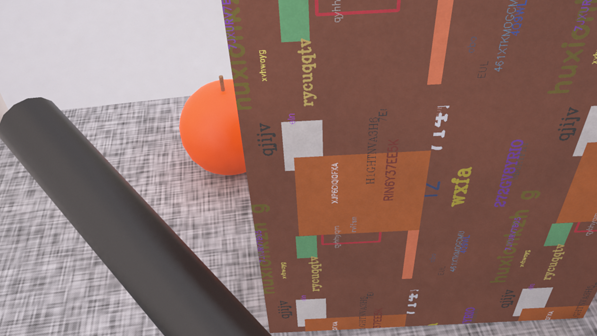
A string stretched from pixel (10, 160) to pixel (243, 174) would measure 6.5 in.
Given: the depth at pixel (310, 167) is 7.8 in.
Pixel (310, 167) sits 7.8 in from the camera.
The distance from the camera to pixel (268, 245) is 8.9 in.
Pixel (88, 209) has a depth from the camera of 6.4 in.
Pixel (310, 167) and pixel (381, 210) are 1.4 in apart.
